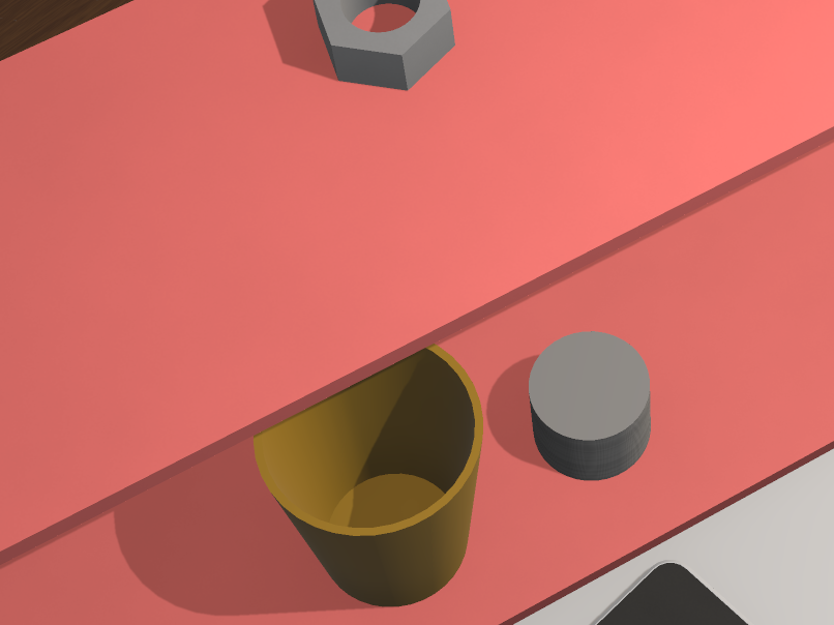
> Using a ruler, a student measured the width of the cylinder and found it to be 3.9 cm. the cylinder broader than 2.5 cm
yes
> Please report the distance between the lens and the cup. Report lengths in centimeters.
approximately 87.8 cm
